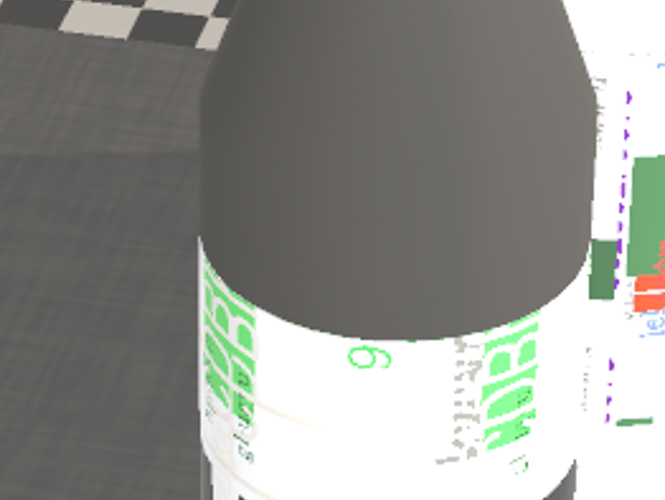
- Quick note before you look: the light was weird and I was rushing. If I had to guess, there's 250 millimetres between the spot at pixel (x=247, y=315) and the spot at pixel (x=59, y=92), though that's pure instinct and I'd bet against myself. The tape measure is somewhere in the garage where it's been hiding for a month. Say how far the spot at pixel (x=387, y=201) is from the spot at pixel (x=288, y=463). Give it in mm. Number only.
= 52
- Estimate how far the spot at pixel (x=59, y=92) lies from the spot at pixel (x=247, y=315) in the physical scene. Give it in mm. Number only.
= 275
